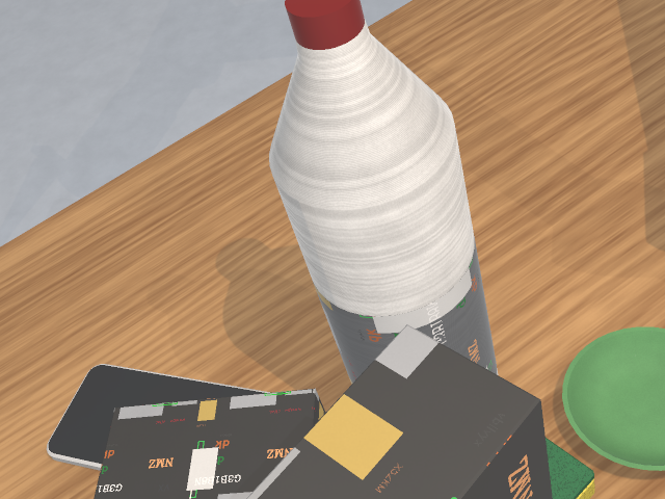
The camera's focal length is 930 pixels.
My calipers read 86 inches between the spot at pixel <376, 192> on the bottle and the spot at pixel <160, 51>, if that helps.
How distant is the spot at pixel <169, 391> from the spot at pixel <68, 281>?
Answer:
6.6 inches
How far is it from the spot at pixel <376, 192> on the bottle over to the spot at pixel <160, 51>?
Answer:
86 inches
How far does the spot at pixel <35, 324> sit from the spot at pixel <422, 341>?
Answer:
20 inches
